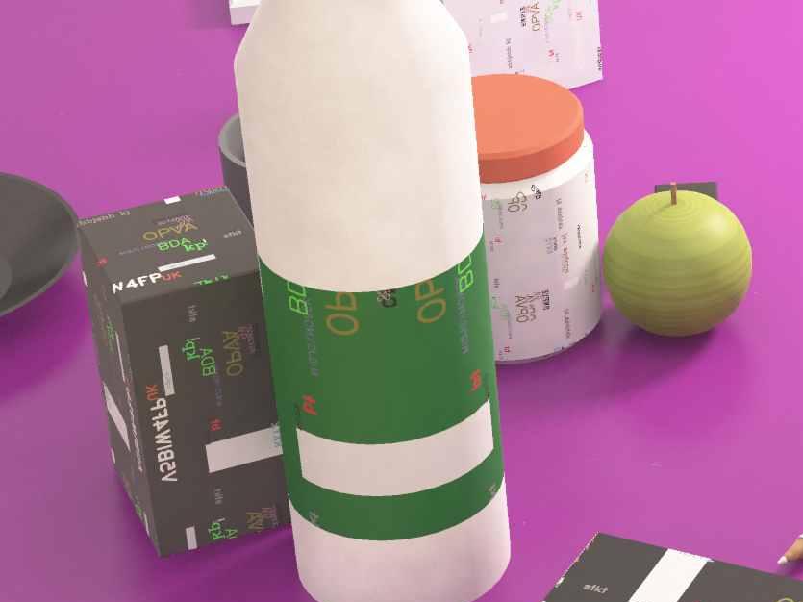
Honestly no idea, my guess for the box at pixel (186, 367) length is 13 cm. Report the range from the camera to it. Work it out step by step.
Physical size ≈ 14.3 cm
Endpoints: (160, 201), (215, 542)
Apparent size = sqrt((215 - 160)^2 + (542 - 201)^2) = 345 px
Focal length ≈ 3350 px
Distance from the camera = focal length * physical size / apparent size = 3350 * 14.3 / 345 = 138.9 cm
